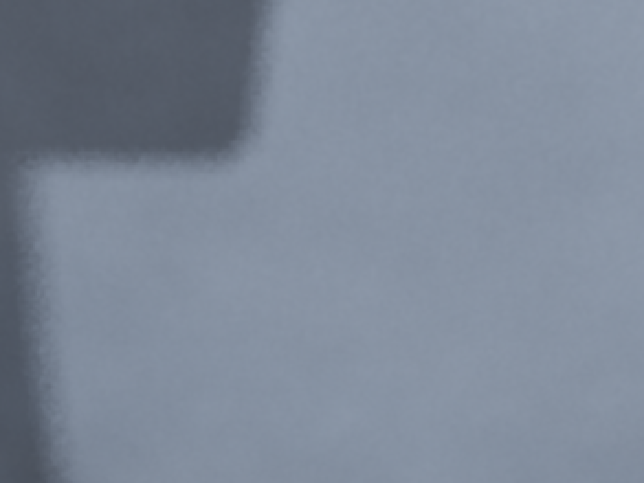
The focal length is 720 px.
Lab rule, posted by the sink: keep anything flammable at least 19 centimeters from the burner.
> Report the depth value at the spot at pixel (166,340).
roughly 10.9 centimeters
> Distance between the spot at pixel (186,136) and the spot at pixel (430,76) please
roughly 3.1 centimeters
